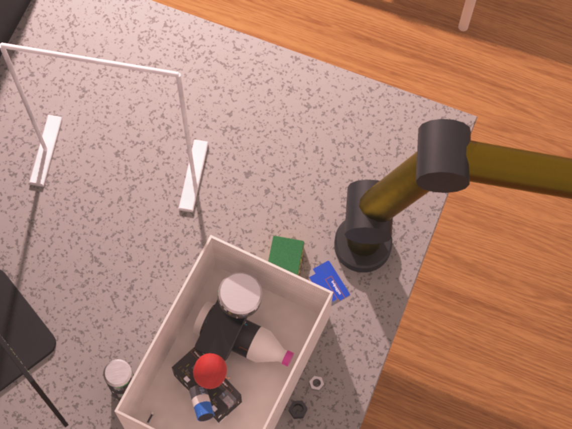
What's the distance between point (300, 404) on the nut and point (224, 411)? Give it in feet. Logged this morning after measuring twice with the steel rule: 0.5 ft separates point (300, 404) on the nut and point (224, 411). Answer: 0.5
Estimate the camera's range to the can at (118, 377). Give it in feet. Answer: 7.3
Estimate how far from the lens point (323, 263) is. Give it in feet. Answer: 8
